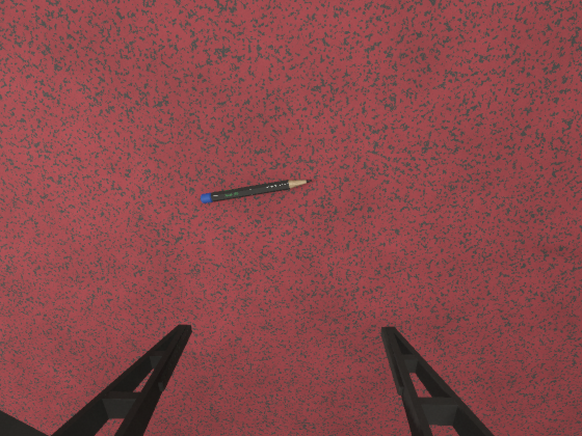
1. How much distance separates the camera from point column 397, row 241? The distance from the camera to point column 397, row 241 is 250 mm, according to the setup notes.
250 mm.
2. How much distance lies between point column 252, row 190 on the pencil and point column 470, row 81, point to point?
171 mm.
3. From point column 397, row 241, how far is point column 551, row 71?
155 mm.
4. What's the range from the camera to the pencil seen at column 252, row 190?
236 mm.
